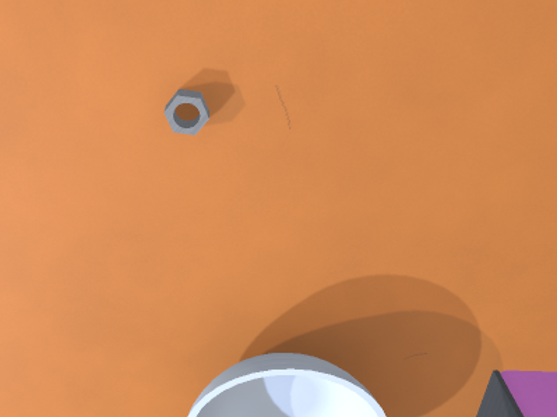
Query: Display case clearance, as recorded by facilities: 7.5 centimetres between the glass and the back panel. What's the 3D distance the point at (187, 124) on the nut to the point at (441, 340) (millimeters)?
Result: 143
